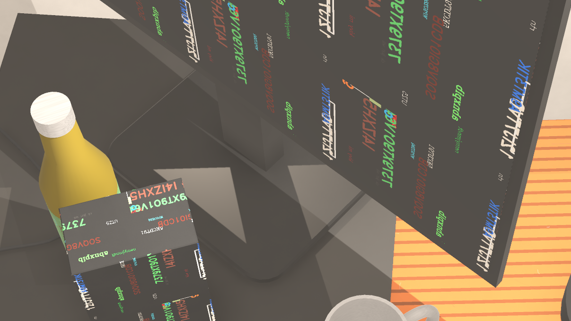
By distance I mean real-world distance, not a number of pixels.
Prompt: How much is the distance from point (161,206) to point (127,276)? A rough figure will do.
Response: 2 inches

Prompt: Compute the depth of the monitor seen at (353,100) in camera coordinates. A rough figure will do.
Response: 32 inches

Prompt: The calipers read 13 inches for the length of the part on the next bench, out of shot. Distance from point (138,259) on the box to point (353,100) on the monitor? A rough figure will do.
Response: 8 inches

